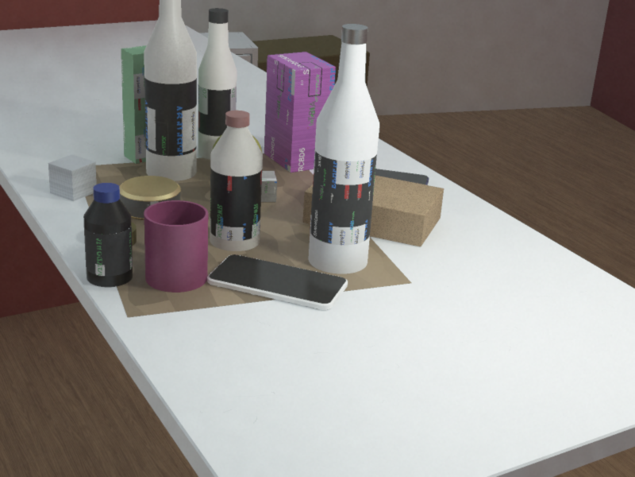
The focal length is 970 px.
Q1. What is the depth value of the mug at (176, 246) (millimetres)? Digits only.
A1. 1126

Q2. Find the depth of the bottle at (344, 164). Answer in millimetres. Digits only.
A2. 1157

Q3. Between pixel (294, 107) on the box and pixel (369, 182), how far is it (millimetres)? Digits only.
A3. 335

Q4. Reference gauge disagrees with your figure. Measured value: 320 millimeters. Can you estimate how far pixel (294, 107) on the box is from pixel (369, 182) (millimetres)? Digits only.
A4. 320

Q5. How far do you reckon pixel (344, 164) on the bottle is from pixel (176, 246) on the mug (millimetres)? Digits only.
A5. 210

